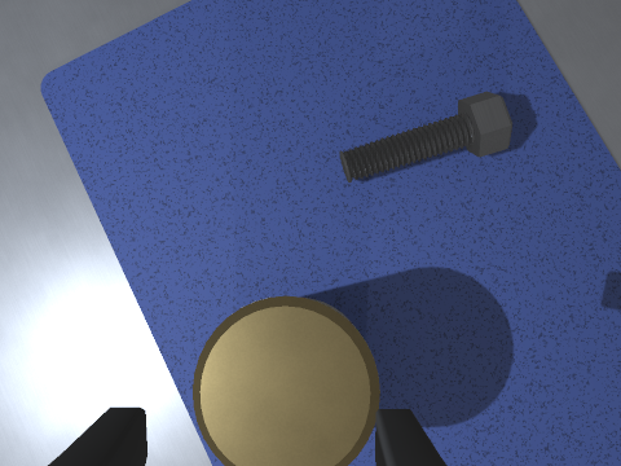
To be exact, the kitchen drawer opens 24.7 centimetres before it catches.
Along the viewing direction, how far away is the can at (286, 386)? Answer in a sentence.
The can at (286, 386) sits 21.3 centimetres from the camera.
